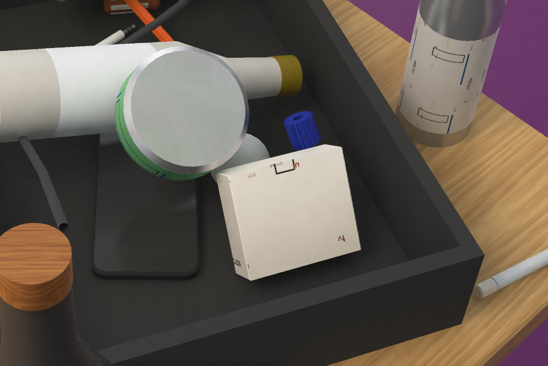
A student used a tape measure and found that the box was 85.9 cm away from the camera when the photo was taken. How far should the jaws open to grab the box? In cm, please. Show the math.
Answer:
Distance from the camera = 85.9 cm (given)
Opposite edges: (227, 227), (351, 196)
Size in pixels = √((351 - 227)² + (227 - 196)²) = 128 px
Focal length ≈ 1290 px
Actual size = distance from the camera · size in pixels / focal length = 85.9 · 128 / 1290 = 8.5 cm
